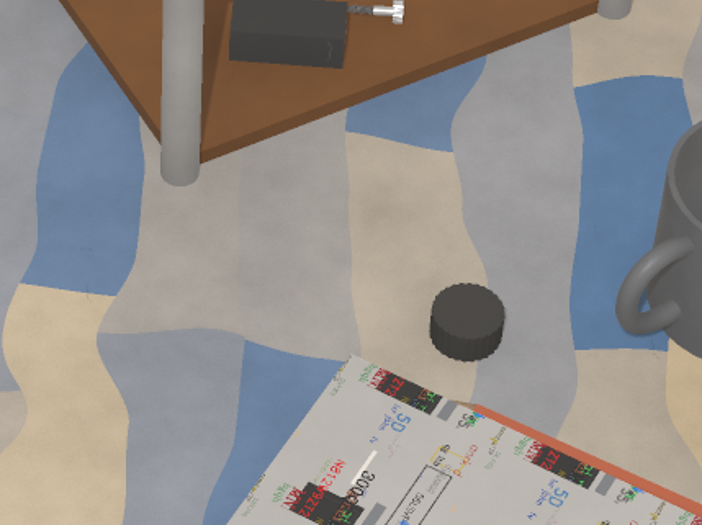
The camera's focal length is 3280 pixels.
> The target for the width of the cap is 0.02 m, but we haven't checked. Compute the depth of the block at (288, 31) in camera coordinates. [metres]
1.63 m.
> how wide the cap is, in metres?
0.03 m.
